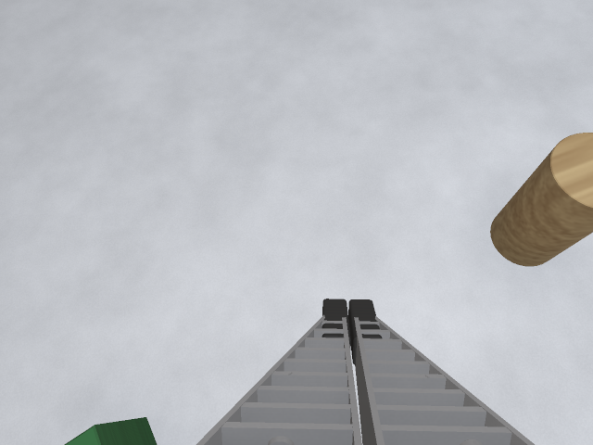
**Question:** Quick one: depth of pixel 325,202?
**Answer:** About 22.4cm.

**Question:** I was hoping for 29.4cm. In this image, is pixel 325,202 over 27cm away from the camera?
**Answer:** No.

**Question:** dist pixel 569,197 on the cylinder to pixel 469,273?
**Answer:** About 7.3cm.

